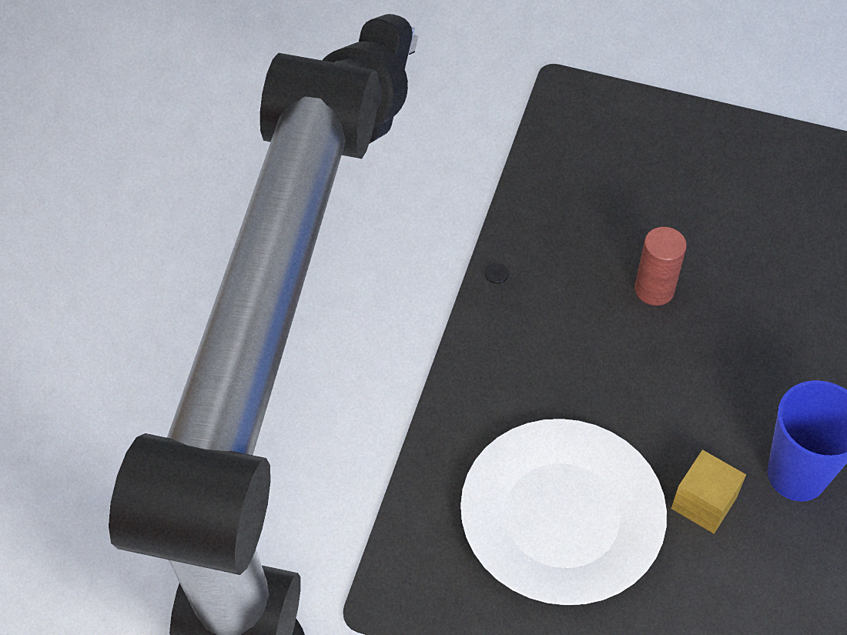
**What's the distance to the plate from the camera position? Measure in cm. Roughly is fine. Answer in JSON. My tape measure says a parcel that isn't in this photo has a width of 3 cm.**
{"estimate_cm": 119}

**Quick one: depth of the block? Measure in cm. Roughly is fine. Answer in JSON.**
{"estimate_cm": 117}

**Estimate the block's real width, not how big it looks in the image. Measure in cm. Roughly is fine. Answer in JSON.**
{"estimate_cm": 4}

